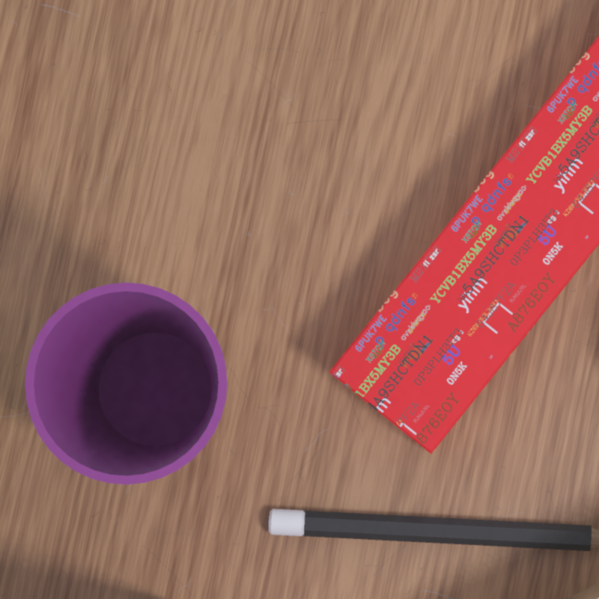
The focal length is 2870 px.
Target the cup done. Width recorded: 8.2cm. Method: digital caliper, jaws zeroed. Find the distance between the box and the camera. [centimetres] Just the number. 125.7
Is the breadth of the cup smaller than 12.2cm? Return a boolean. True
